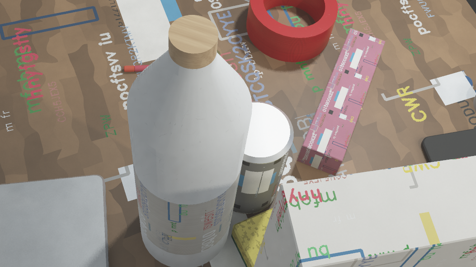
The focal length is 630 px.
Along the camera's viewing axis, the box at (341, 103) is 70.9 centimeters out.
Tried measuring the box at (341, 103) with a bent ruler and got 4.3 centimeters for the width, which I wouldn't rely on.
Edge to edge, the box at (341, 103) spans 4.6 centimeters.
